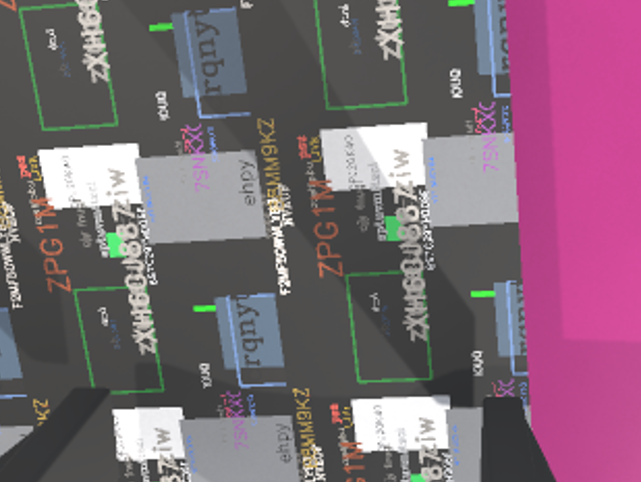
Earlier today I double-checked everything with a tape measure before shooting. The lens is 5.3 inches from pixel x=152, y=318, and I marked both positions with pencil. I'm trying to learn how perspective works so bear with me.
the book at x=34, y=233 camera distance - 5.3 inches
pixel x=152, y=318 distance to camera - 5.3 inches
